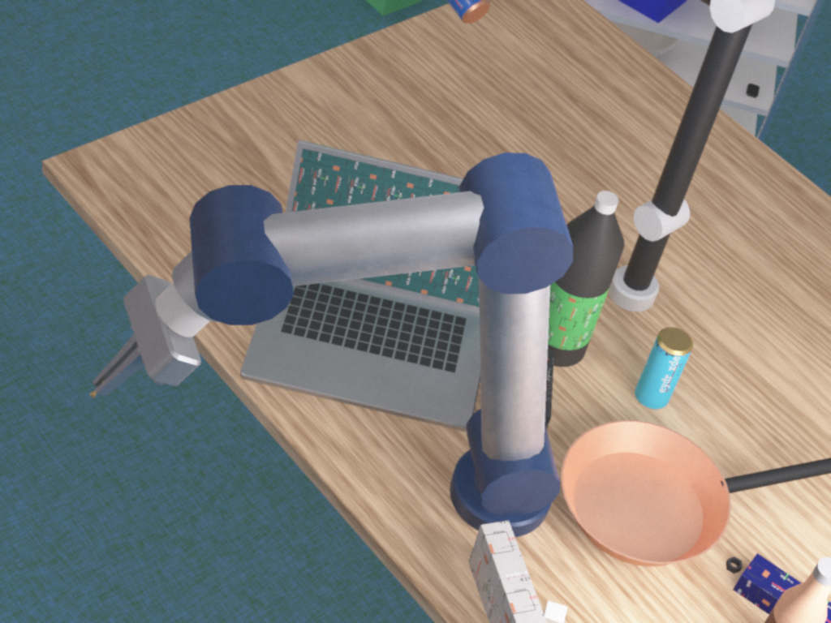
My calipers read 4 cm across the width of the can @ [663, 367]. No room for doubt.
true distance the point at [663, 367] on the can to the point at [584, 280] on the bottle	14 cm
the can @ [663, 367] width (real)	4 cm
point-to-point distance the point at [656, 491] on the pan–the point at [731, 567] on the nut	12 cm
